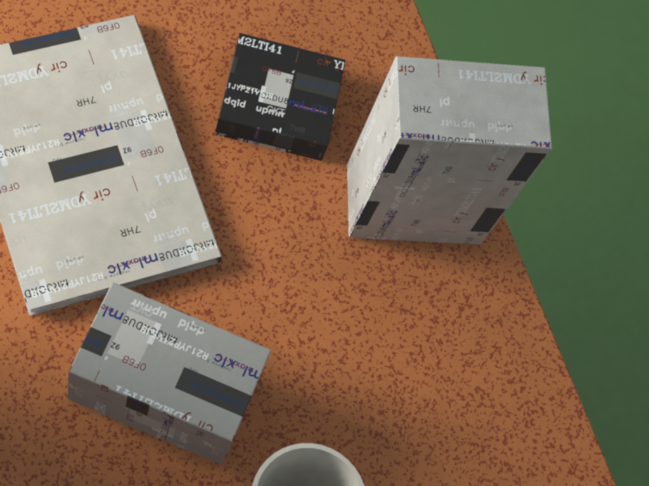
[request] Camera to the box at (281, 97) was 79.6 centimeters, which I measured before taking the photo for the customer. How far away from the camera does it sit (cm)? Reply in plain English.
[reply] In camera coordinates, the box at (281, 97) has a depth of 79.6 cm.
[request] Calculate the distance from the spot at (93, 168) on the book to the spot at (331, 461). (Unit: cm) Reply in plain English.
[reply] The spot at (93, 168) on the book and the spot at (331, 461) are 22 cm apart.
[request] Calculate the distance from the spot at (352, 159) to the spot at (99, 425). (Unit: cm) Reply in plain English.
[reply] Straight-line distance, the spot at (352, 159) to the spot at (99, 425): 20.4 cm.
